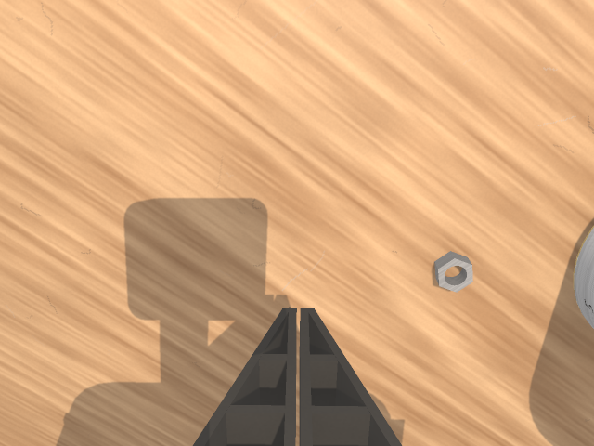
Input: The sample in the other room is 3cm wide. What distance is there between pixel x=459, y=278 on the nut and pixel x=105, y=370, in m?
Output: 0.156 meters
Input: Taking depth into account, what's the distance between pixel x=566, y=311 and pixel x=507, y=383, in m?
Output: 0.041 meters
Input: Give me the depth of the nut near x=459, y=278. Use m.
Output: 0.202 meters
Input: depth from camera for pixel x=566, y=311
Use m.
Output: 0.209 meters
